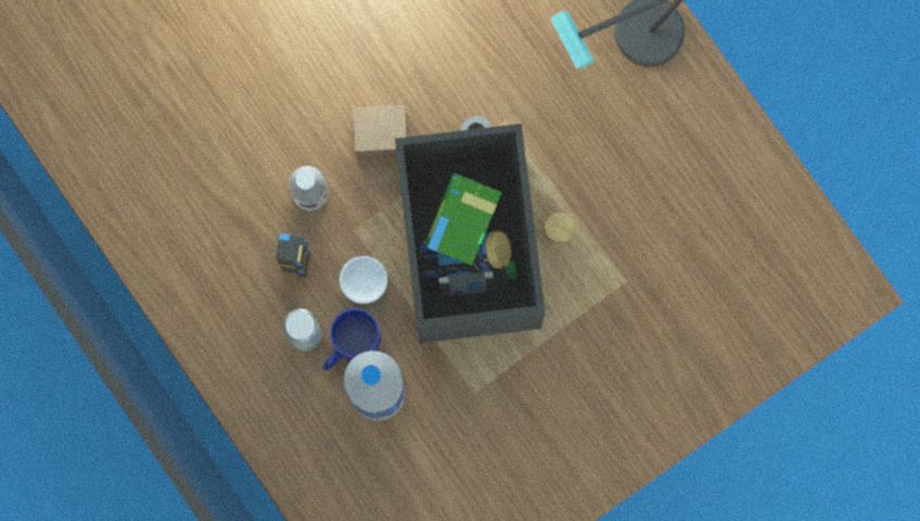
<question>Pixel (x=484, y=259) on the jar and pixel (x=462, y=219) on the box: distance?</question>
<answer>Approx. 0.09 meters</answer>
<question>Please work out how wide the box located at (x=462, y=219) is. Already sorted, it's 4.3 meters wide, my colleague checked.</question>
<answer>Roughly 0.08 meters. The 4.3 meters figure must have the wrong number or unit.</answer>
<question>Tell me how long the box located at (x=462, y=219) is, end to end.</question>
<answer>Approx. 0.12 meters</answer>
